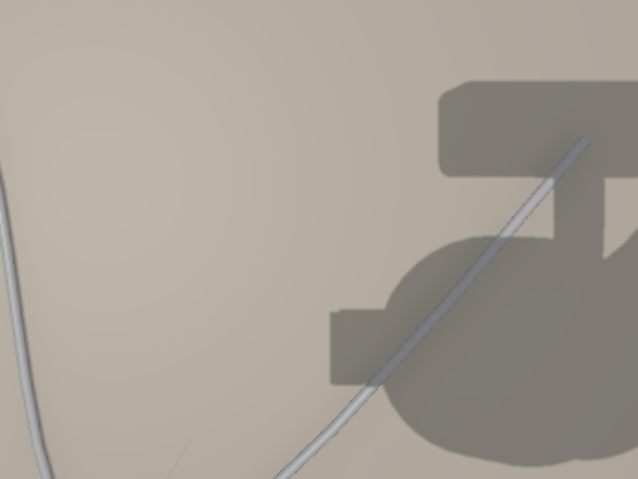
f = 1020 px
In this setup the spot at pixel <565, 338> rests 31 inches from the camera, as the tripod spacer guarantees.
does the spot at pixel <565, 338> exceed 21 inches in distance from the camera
Yes
